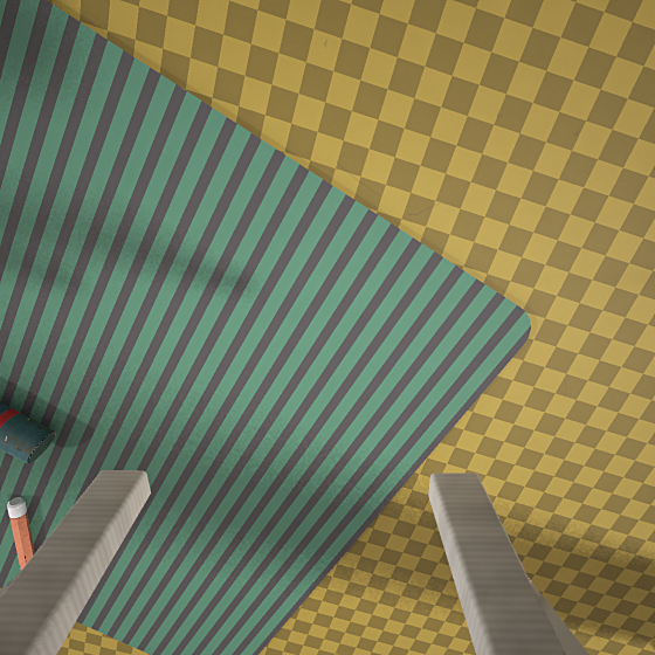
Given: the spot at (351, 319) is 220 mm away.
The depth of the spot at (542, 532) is 265 mm.
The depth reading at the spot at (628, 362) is 222 mm.
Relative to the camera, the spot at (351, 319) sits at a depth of 220 mm.
